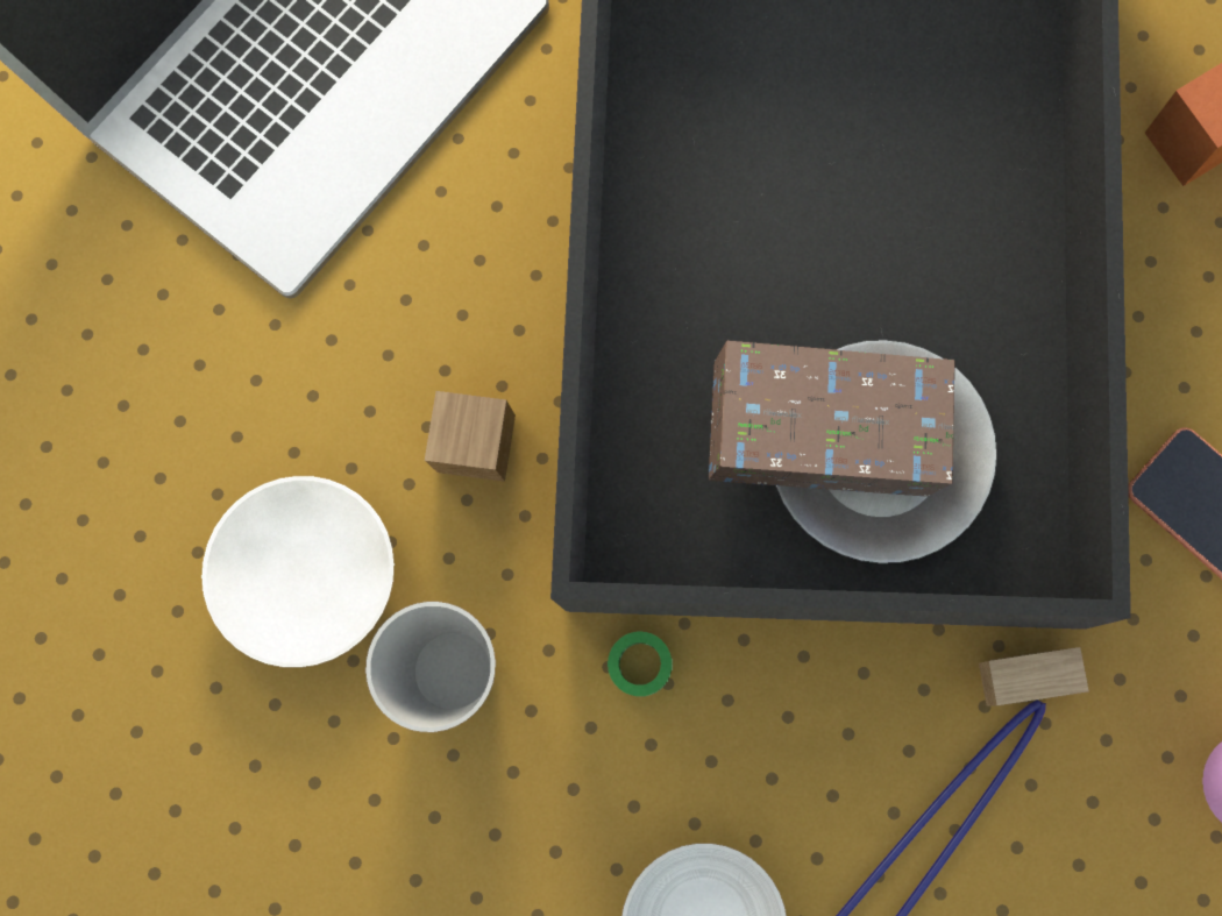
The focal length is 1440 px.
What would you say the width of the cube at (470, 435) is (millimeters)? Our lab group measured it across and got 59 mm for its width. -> 59 mm.
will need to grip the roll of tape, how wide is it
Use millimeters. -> 47 mm.
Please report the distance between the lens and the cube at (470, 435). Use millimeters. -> 1047 mm.
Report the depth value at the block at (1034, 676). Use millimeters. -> 1028 mm.
